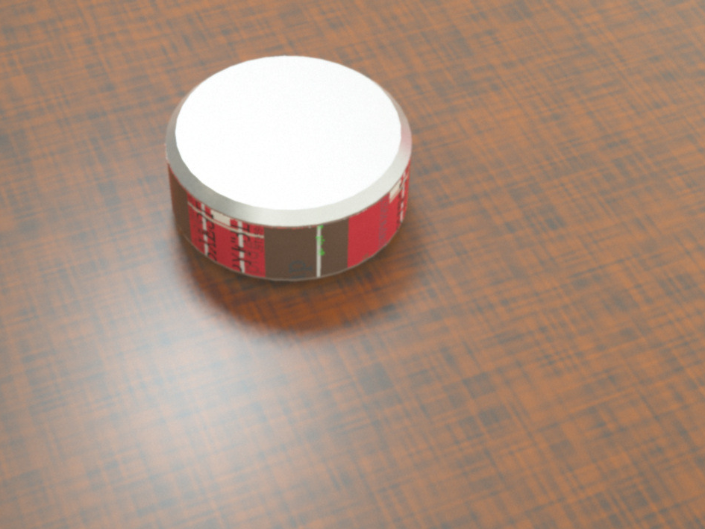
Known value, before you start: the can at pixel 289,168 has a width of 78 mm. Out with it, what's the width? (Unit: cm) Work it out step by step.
True size = 7.8 cm (your figure)
So the width is 7.8 cm.
